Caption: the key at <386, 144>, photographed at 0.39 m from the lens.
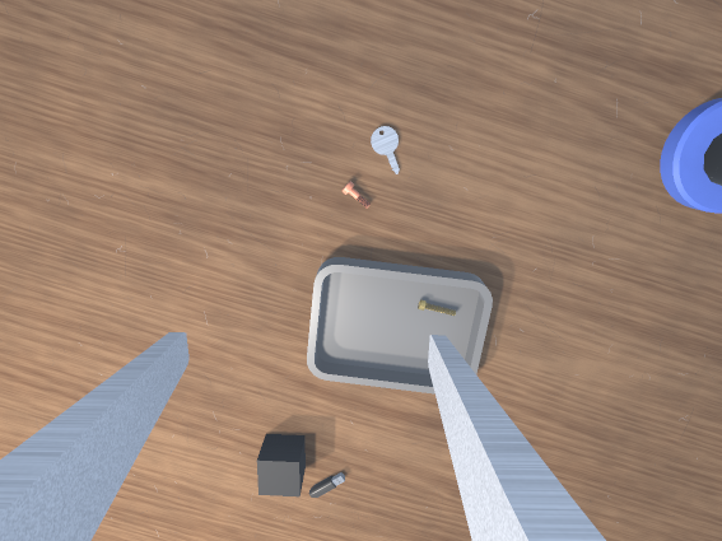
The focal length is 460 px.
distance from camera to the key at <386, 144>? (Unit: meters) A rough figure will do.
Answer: 0.39 m
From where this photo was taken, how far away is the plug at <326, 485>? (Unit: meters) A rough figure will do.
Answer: 0.48 m
